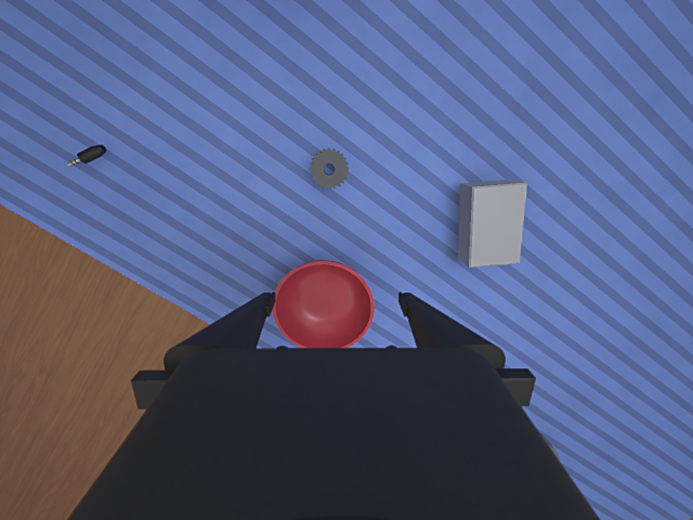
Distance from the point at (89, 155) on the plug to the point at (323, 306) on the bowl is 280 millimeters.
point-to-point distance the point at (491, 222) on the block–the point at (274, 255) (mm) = 229
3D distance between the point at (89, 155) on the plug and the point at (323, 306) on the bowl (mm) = 280
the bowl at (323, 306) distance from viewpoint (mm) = 381
